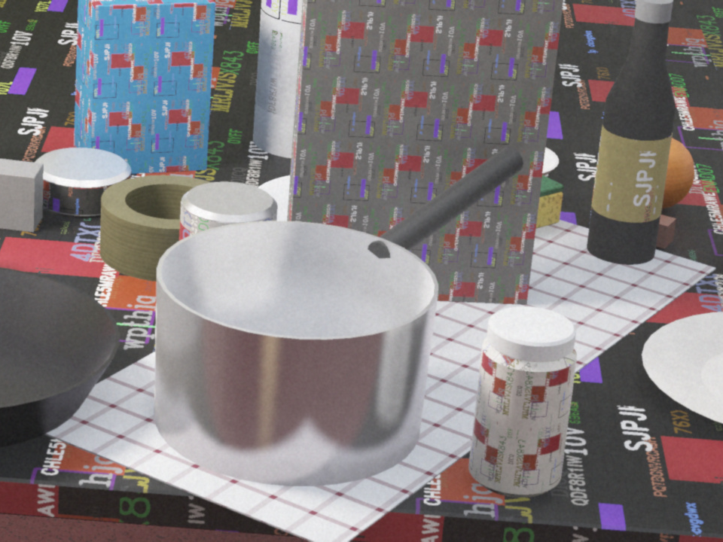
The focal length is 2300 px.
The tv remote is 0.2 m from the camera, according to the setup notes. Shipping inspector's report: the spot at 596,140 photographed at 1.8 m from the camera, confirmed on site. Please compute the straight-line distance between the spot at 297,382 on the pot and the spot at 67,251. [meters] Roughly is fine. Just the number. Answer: 0.3
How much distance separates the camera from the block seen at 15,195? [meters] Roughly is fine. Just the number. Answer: 1.5
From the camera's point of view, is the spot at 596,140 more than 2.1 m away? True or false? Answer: false
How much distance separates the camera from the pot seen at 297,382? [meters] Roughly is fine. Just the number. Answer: 1.2
